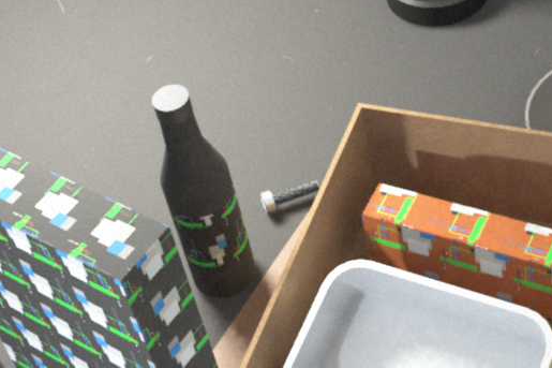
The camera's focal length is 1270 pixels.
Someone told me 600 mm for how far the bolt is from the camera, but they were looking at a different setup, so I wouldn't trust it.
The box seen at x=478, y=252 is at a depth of 1052 mm.
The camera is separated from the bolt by 1222 mm.
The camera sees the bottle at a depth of 1073 mm.
